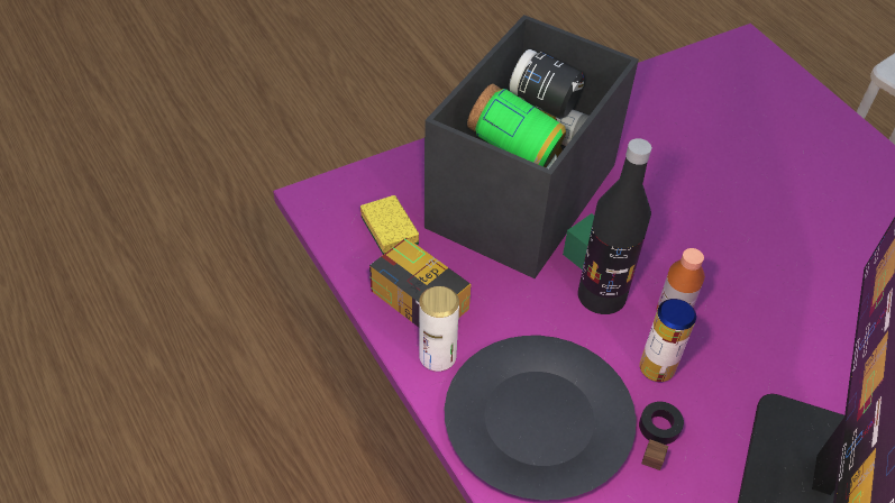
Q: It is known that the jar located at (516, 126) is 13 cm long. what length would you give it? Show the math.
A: Actual span = 13.0 cm, as given
No estimate is needed, so the answer is 13.0 cm.
